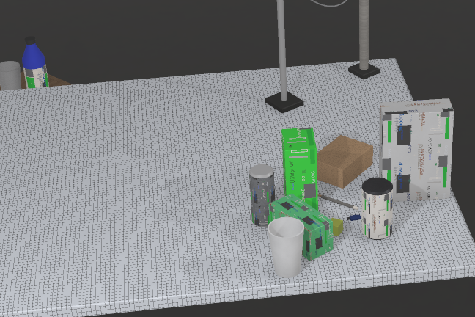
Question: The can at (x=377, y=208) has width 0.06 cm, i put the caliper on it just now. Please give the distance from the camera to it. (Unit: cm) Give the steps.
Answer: 0.06 cm can't be right, so I'll go by the picture.
Actual size ≈ 6.5 cm
Opposite edges: (361, 208), (392, 208)
Size in the image = 392 - 361 = 31 px
Focal length ≈ 1190 px
Distance = focal length · actual size / size in the image = 1190 · 6.5 / 31 = 249.5 cm
